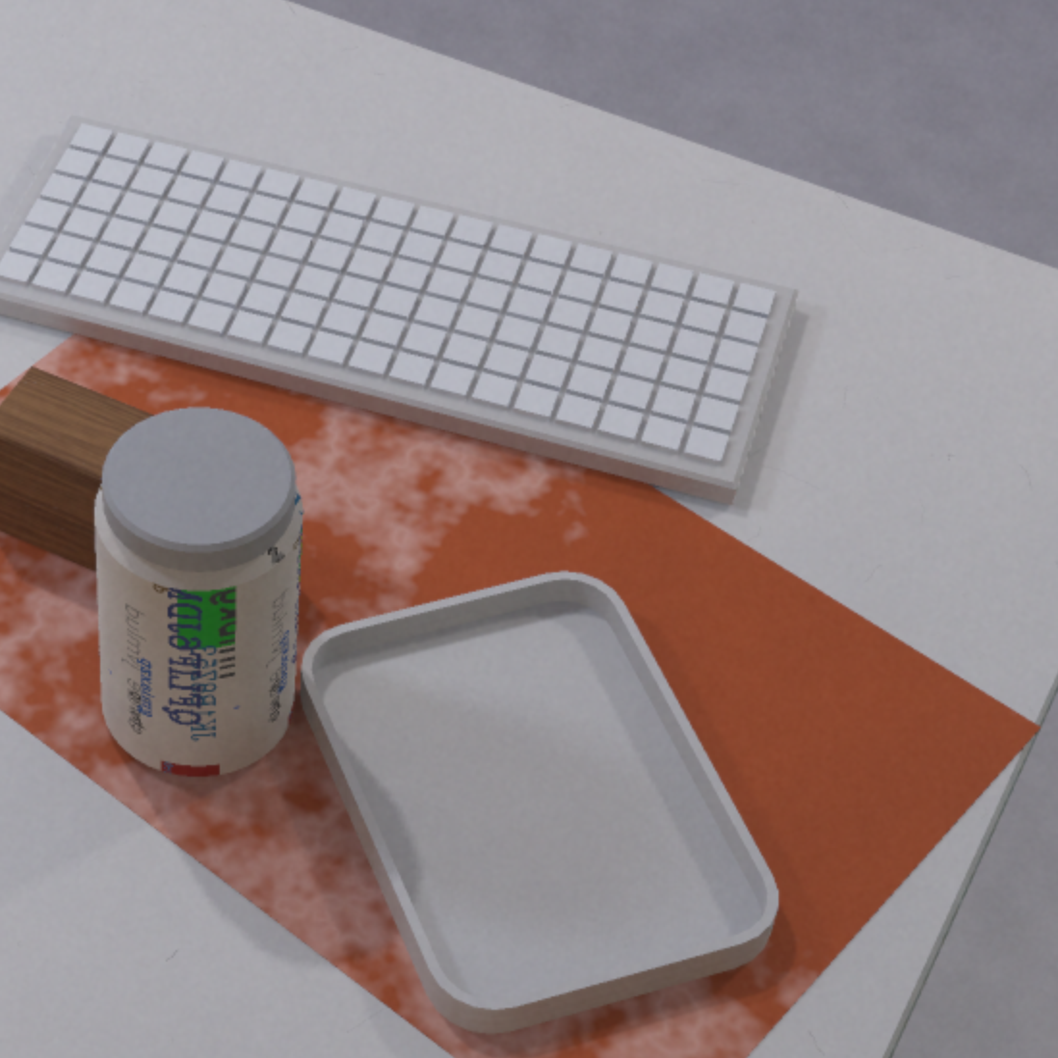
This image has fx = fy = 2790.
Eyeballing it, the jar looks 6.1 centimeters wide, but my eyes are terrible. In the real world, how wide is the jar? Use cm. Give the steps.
Distance ≈ 104.5 cm
Opposite edges: (99, 591), (297, 591)
Size in the image = 297 - 99 = 198 px
True size = distance × size in the image / focal length = 104.5 × 198 / 2790 = 7.4 cm
